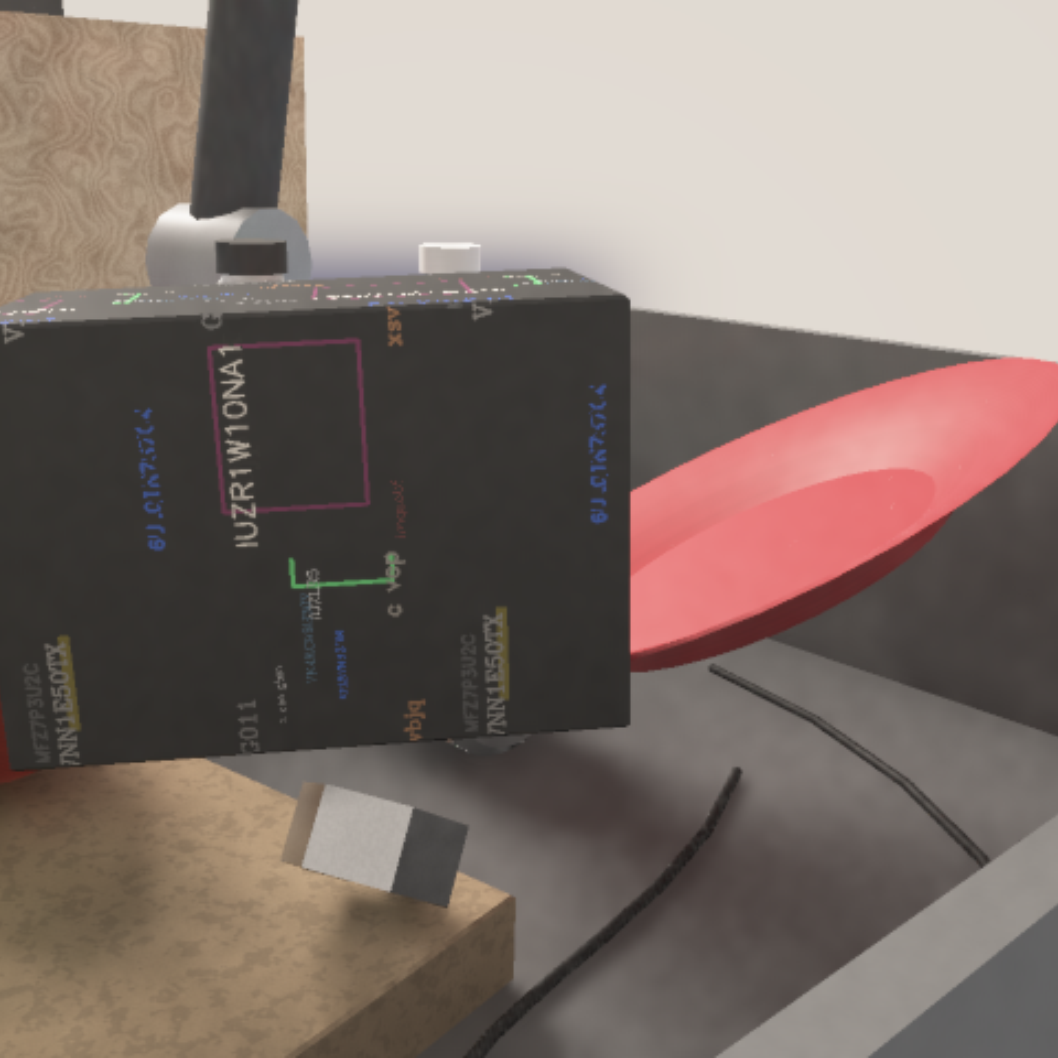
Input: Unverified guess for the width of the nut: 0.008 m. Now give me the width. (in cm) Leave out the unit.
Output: 1.6
